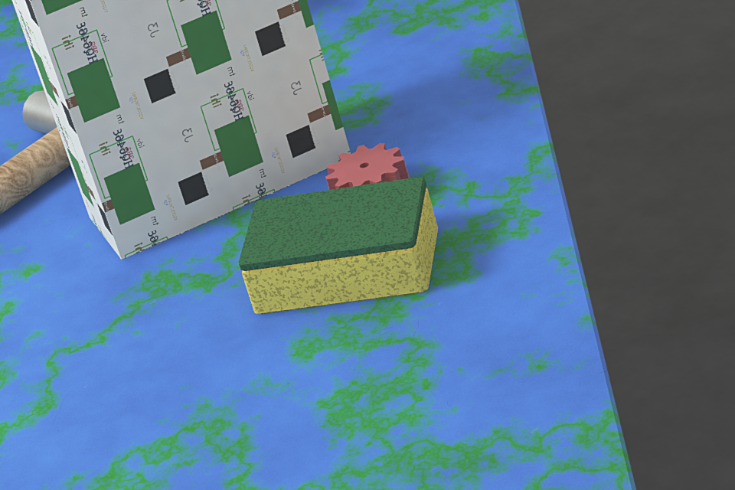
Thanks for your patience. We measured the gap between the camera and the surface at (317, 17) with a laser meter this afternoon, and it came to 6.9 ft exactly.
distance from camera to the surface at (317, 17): 6.9 ft.
